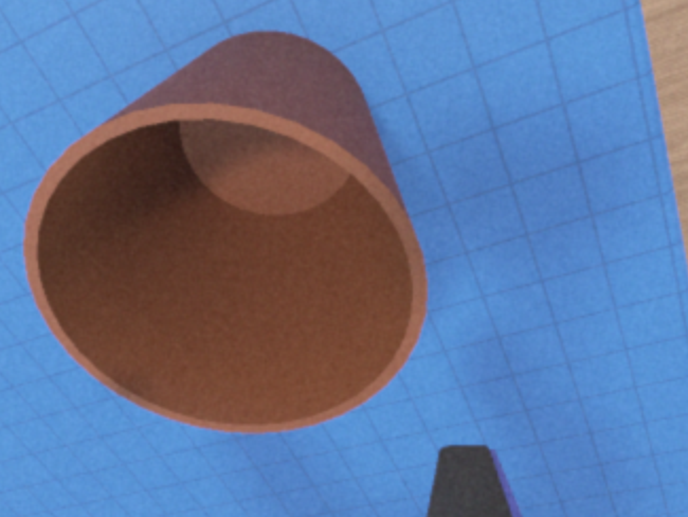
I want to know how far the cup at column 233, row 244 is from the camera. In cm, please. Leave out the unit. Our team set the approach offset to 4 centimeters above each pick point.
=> 21.9
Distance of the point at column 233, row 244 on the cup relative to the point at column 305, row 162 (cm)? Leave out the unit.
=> 3.4
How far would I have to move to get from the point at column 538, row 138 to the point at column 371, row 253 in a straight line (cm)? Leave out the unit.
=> 6.7
